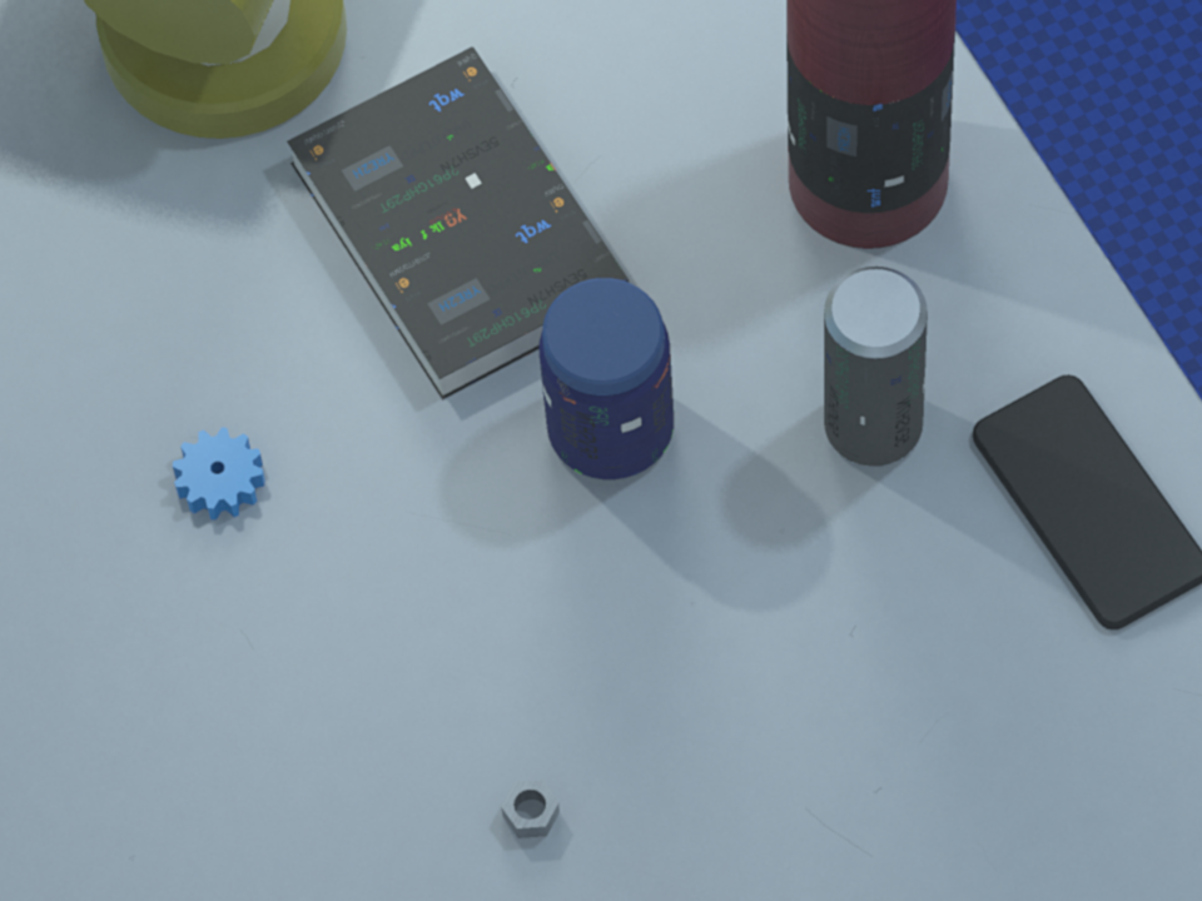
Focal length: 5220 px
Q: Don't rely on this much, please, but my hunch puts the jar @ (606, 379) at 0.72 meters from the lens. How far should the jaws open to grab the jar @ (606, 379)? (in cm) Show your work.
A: Depth ≈ 270.2 cm
Edge pixels: (543, 382), (671, 375)
Apparent span = √((671 − 543)² + (382 − 375)²) = 128 px
True span = depth × apparent span / focal length = 270.2 × 128 / 5220 = 6.6 cm
